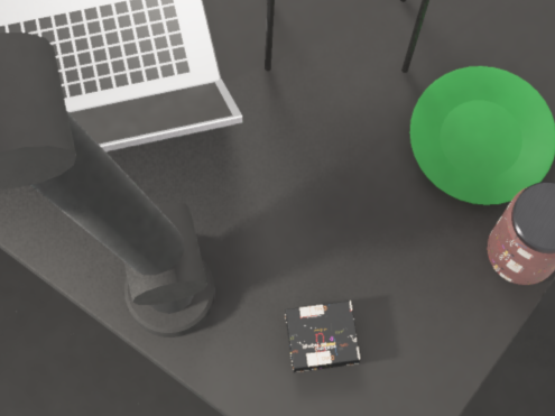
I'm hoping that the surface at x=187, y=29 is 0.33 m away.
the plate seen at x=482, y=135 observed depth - 1.61 m
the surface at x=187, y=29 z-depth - 1.64 m
